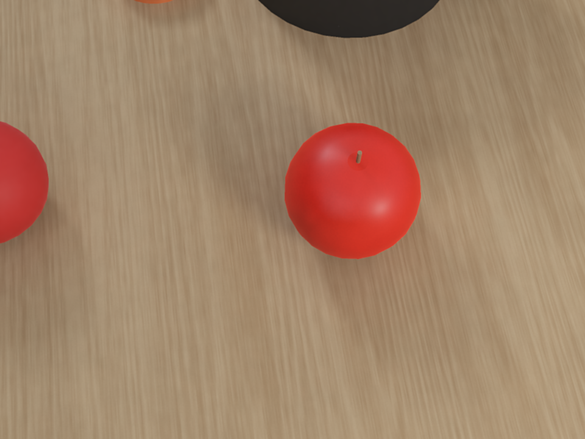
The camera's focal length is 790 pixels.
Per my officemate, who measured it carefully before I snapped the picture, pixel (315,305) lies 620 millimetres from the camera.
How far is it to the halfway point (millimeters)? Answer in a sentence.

That comes to 310 millimetres.

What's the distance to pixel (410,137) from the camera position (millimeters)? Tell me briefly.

Depth: 682 millimetres.

